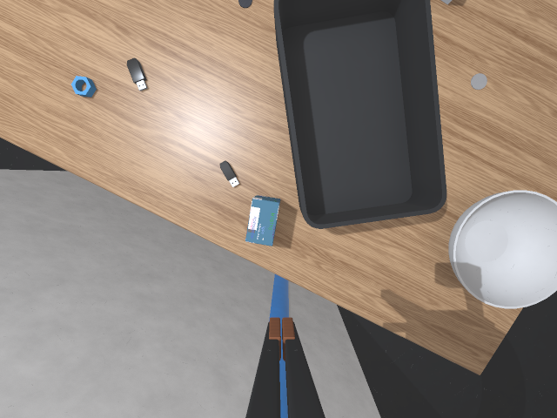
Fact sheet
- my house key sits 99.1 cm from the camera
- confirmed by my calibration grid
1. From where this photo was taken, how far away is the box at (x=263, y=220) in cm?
39.1
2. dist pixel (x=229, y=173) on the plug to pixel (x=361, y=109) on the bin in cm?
21.9
